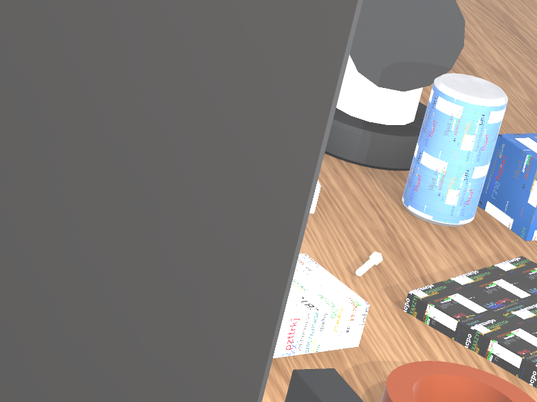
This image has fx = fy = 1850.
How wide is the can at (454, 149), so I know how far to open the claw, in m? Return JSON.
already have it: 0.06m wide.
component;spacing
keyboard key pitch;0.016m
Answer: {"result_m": 0.06}
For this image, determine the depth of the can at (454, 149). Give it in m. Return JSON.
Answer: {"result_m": 1.47}
